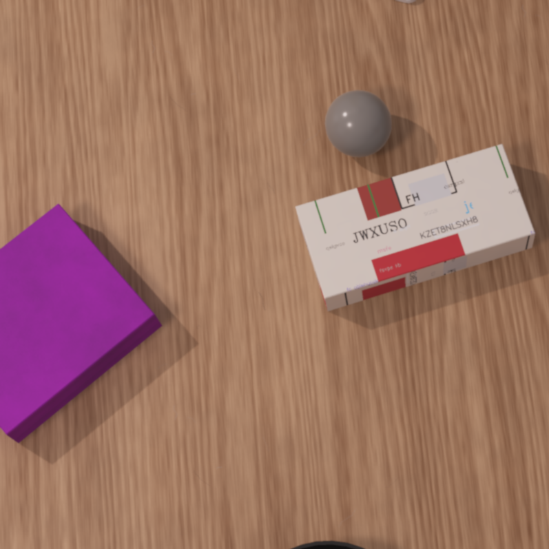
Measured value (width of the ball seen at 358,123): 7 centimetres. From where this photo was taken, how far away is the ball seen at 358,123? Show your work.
Actual size = 7.0 cm (as stated)
Endpoints: (325, 123), (391, 123)
Apparent size = 391 - 325 = 66 px
Focal length ≈ 1460 px
Distance = focal length × actual size / apparent size = 1460 × 7.0 / 66 = 154.8 cm
